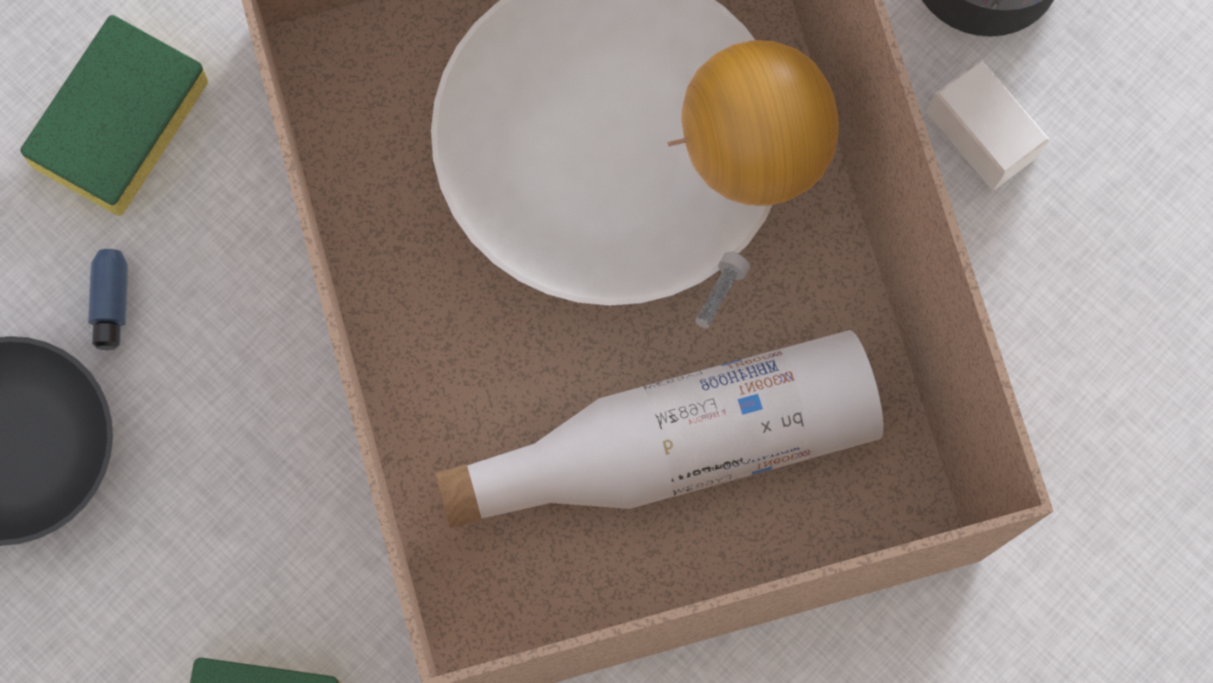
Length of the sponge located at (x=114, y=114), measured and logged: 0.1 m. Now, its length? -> 0.1 m.
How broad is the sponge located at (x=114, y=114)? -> Around 0.07 m.
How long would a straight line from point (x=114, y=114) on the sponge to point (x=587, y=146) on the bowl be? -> Around 0.27 m.
